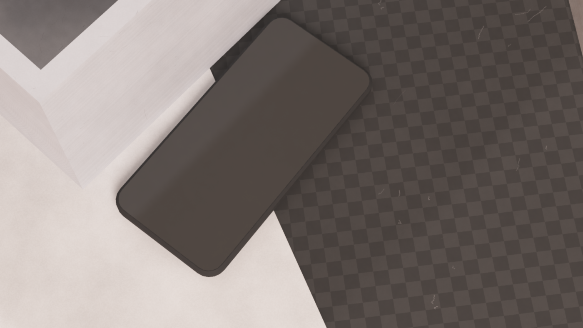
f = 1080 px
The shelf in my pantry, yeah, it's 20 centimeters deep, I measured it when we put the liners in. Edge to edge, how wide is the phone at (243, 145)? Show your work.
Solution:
Depth ≈ 63.1 cm
Opposite edges: (196, 103), (294, 184)
Size in pixels = √((294 − 196)² + (184 − 103)²) = 127 px
Actual size = depth × size in pixels / focal length = 63.1 × 127 / 1080 = 7.4 cm
